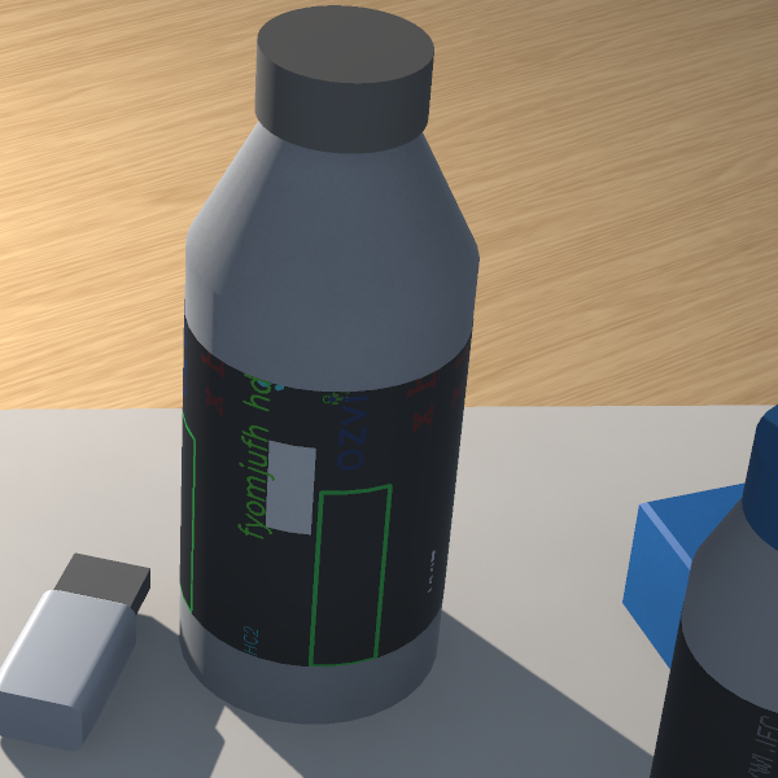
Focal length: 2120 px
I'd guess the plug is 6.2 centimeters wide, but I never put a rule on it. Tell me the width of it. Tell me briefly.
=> The plug measures 2 centimeters across.
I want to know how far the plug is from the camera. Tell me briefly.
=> Seen from the camera, the plug lies at a depth of 40.5 centimeters.
